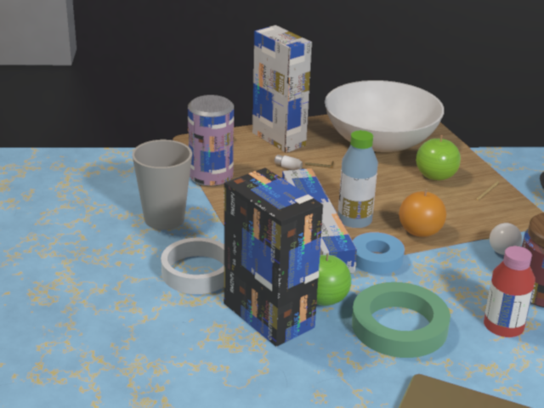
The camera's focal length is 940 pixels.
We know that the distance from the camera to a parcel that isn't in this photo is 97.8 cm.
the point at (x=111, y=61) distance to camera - 358.2 cm.
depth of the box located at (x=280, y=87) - 144.7 cm.
